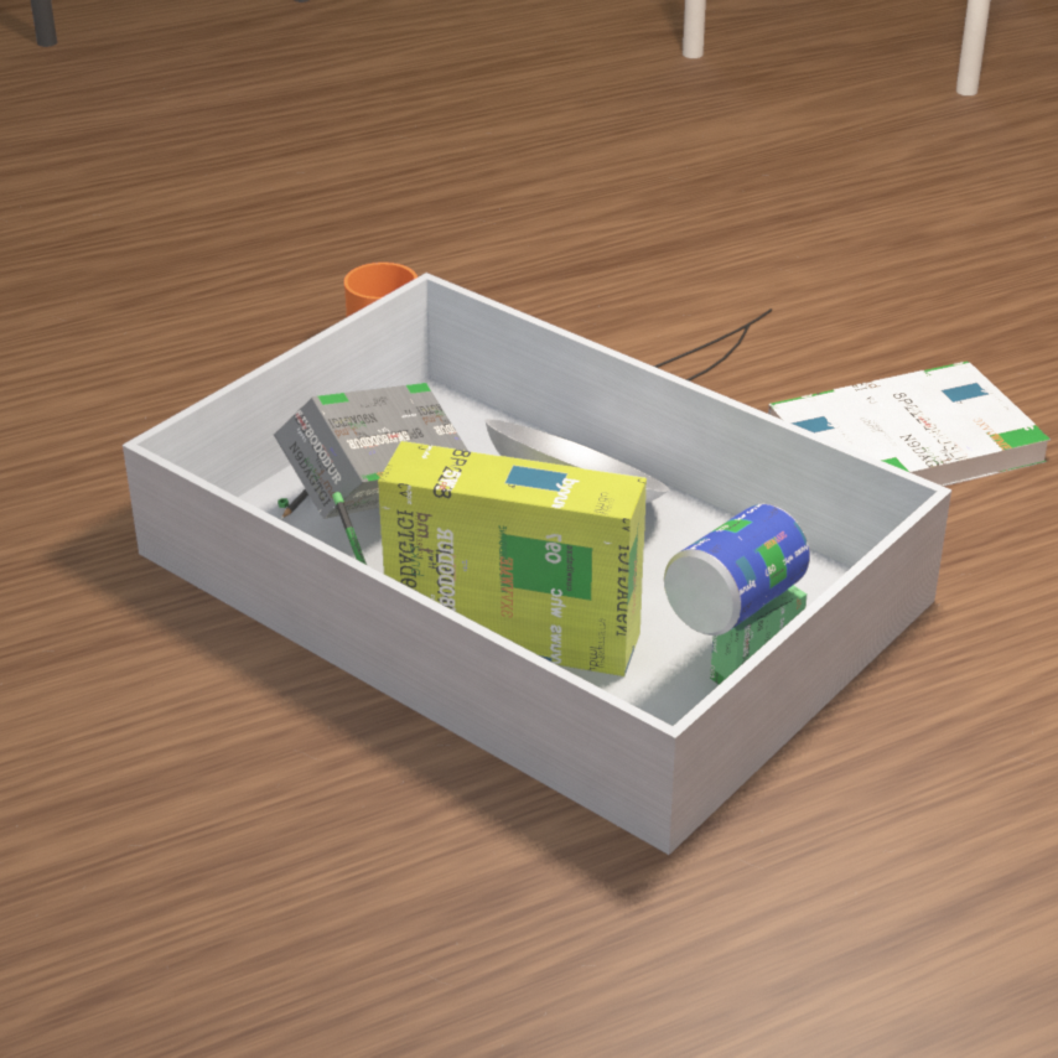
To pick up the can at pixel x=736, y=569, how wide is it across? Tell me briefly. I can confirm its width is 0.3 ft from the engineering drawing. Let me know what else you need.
The physical width of the can at pixel x=736, y=569 comes out to 0.3 ft.

